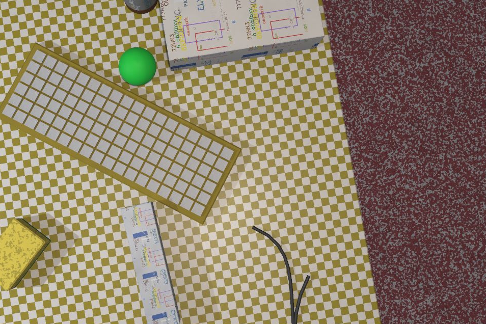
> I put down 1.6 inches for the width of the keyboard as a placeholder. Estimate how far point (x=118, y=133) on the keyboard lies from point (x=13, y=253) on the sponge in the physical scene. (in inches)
Estimated: 9.2 inches.
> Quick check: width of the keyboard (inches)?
Probably around 5 inches.
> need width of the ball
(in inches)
Probably around 2.2 inches.
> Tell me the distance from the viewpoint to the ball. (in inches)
That's 30.4 inches.
